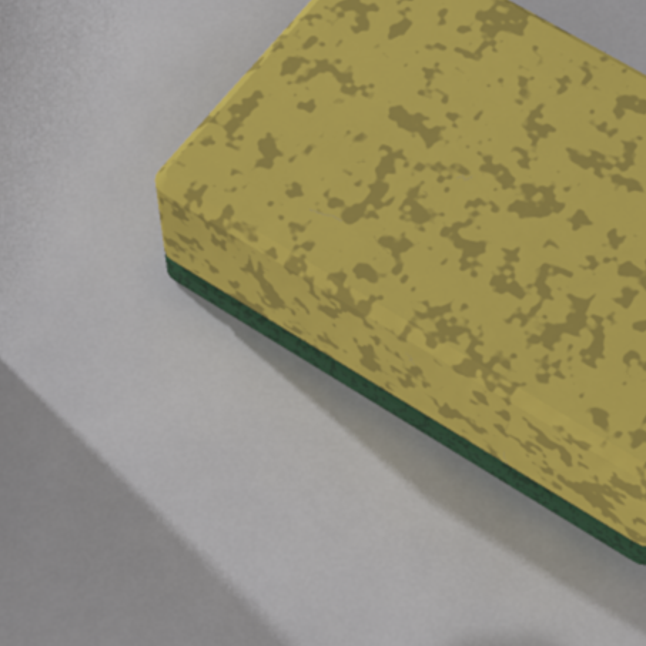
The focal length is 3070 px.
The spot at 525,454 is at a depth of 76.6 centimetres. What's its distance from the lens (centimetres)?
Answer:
76.6 centimetres
